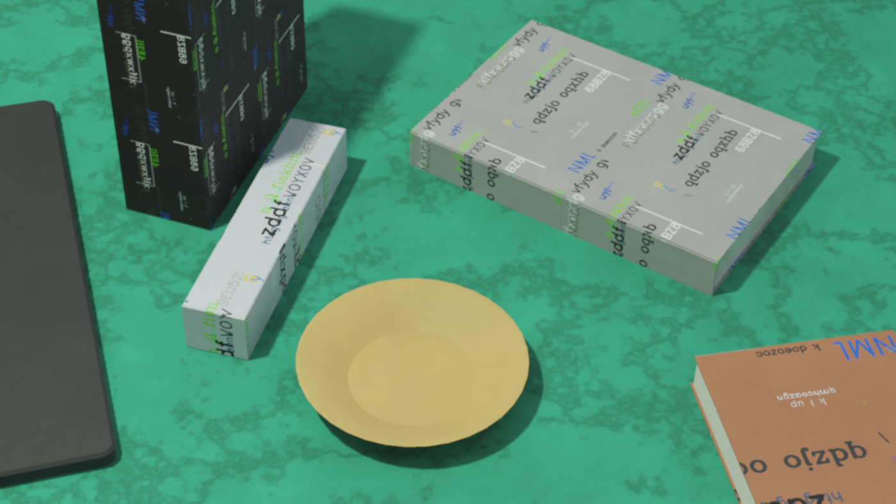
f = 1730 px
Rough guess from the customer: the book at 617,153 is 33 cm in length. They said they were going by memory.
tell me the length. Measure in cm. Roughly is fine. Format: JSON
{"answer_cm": 24}
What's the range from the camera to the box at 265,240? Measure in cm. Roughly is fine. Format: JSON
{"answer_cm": 111}
